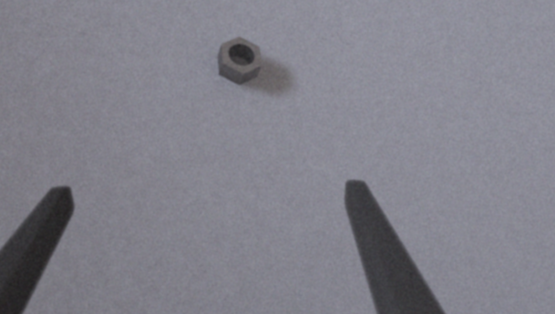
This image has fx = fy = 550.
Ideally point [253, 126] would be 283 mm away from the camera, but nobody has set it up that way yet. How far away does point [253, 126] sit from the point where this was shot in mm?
217 mm
